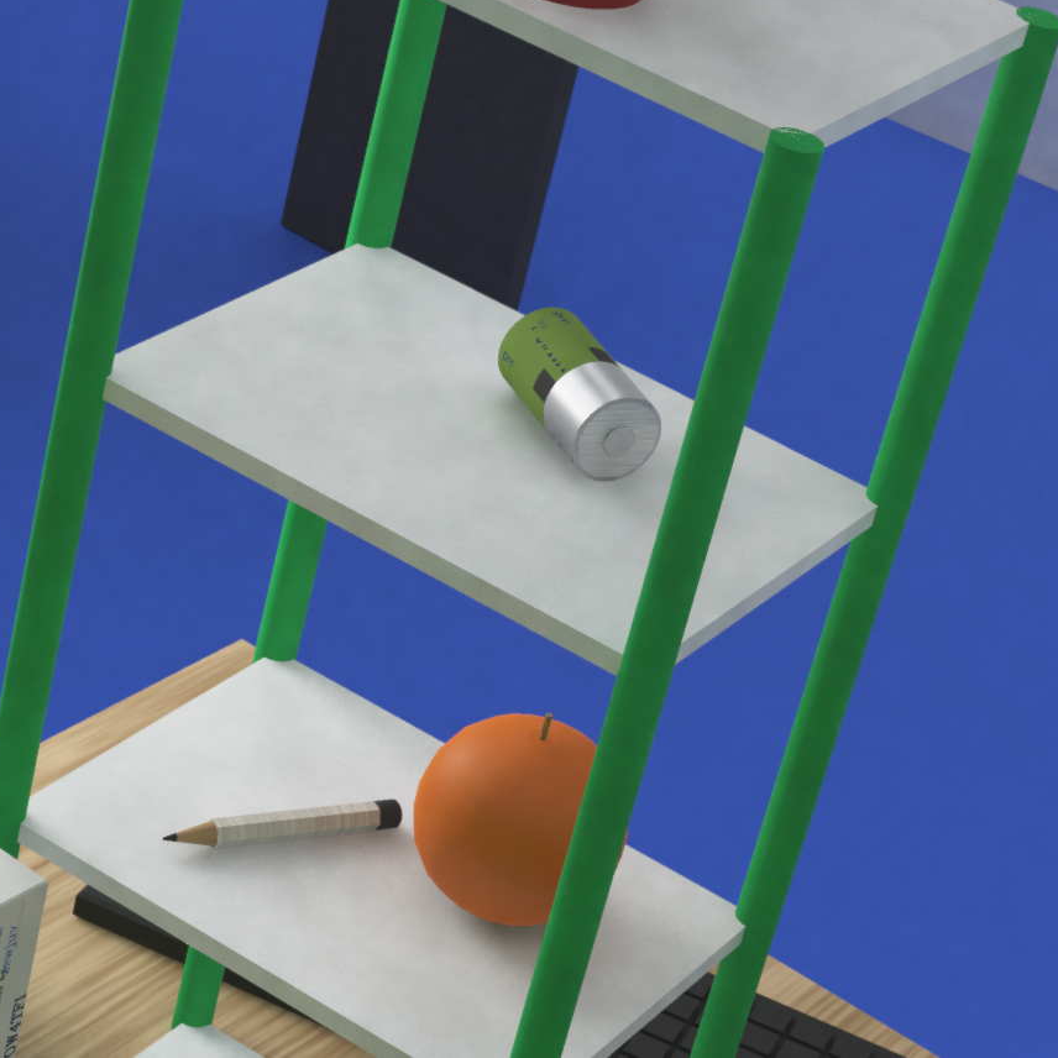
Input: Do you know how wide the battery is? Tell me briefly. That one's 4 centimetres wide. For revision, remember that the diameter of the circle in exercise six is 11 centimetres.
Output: No need to estimate: it's 4 centimetres.
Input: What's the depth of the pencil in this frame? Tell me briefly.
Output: The camera is 165 centimetres from the pencil.
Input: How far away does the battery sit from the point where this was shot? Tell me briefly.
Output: That's 152 centimetres.
